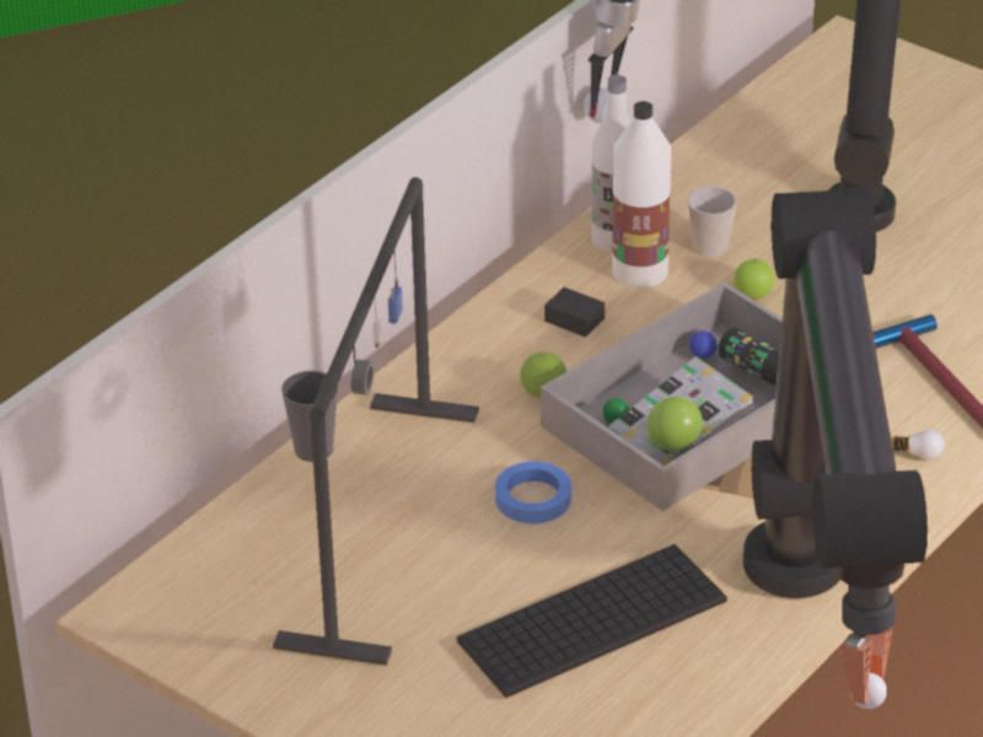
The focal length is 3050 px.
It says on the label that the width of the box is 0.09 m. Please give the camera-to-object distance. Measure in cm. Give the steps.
Physical size = 9.0 cm (as stated)
Edges: (548, 302), (600, 321)
Size in pixels = √((600 − 548)² + (321 − 302)²) = 55 px
Depth = focal length × physical size ÷ size in pixels = 3050 × 9.0 ÷ 55 = 499.1 cm
